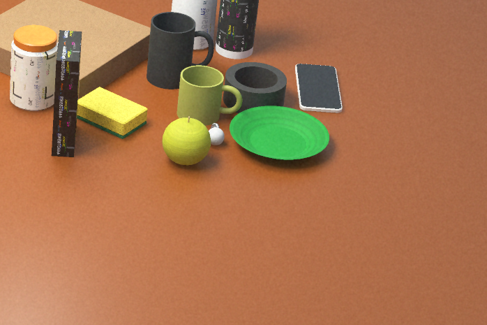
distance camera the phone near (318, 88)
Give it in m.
2.87 metres.

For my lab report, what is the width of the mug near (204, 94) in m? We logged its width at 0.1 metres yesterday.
0.1 metres.

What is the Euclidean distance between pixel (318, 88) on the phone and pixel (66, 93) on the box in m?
0.49 metres.

